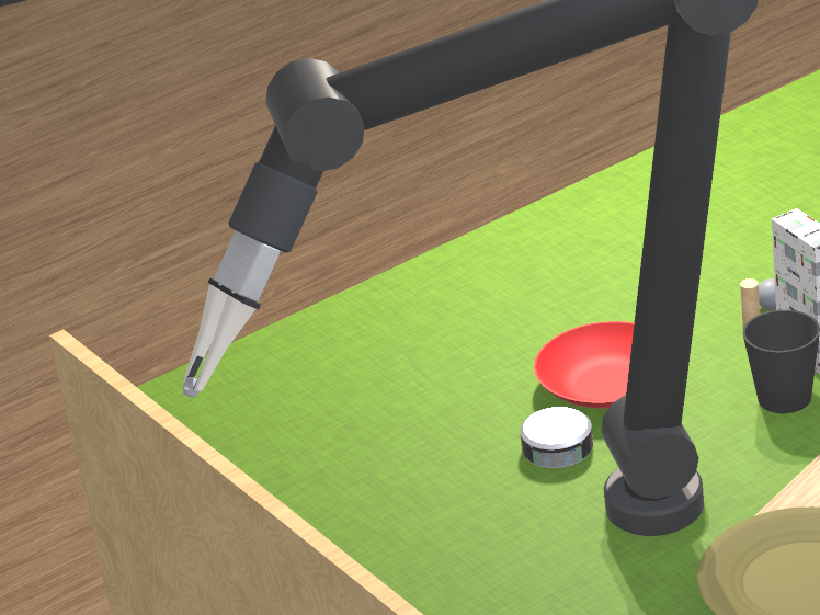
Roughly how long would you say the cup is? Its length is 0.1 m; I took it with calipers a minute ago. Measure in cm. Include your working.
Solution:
True span ≈ 10.0 cm (from the question)
So the length is 10.0 cm.
